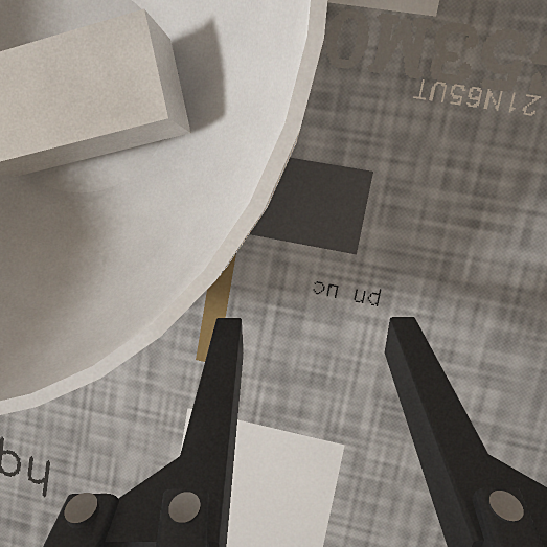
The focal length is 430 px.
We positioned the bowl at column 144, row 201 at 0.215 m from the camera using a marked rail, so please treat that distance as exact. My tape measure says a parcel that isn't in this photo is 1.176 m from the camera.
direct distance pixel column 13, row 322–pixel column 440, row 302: 0.194 m
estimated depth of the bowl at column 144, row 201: 0.215 m
